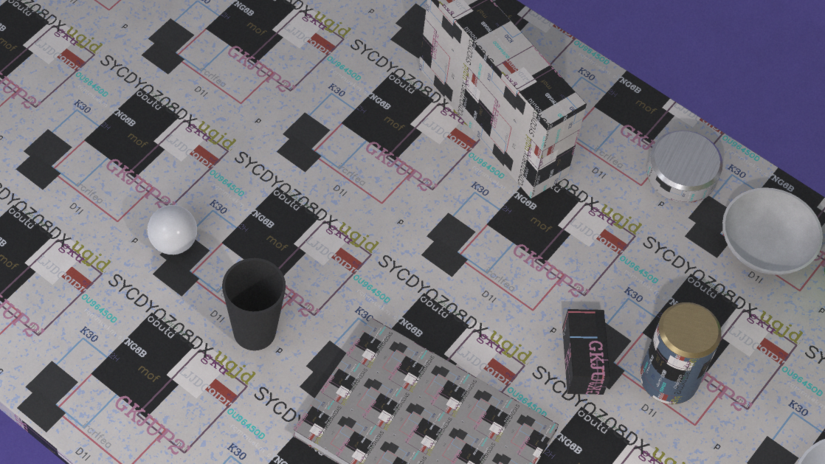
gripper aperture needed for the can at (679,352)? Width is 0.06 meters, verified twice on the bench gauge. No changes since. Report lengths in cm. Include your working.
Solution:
Real span ≈ 6.0 cm (from the question)
No estimate is needed, so the answer is 6.0 cm.
